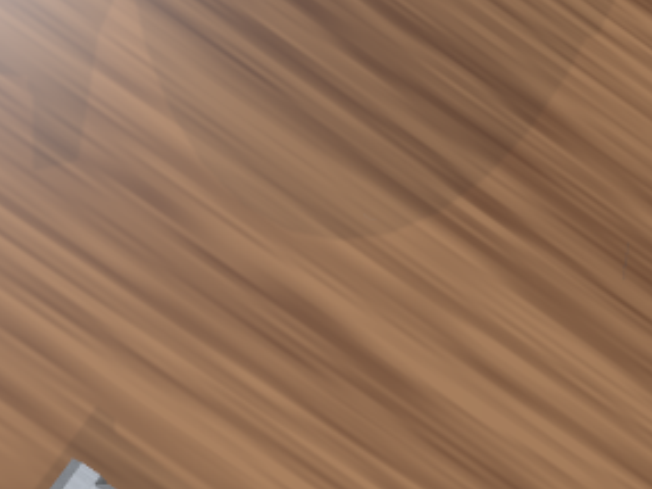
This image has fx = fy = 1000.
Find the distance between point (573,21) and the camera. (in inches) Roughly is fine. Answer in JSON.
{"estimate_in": 8}
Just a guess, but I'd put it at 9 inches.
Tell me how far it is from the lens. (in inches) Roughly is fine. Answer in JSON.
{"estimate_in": 8}
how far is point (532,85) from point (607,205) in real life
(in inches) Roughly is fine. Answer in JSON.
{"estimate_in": 1}
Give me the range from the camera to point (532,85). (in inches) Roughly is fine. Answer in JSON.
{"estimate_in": 8}
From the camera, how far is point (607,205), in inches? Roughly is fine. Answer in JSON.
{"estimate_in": 8}
